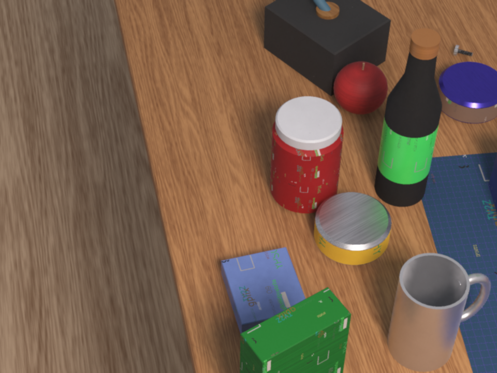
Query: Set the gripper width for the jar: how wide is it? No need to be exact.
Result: 8 cm
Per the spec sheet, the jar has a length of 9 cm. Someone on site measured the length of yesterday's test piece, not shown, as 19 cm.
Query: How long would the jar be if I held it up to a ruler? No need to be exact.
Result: It's 9 cm long.
